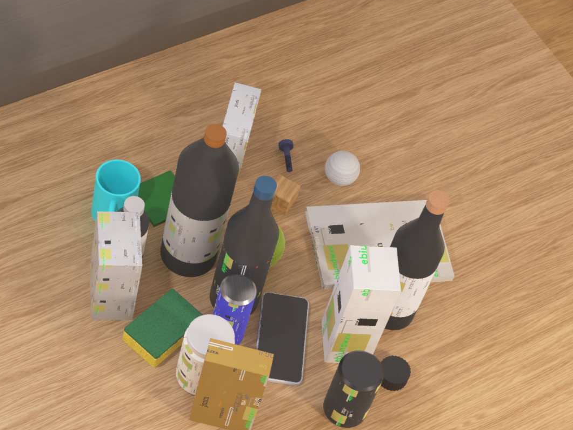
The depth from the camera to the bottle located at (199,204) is 8 ft.
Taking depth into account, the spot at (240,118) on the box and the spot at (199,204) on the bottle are 1 ft apart.
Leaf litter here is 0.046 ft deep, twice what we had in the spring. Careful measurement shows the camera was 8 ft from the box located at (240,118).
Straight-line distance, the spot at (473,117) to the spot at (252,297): 2 ft.
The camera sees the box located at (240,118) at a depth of 8 ft.
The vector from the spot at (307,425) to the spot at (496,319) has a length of 1 ft.
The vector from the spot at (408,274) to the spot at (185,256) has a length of 1 ft.
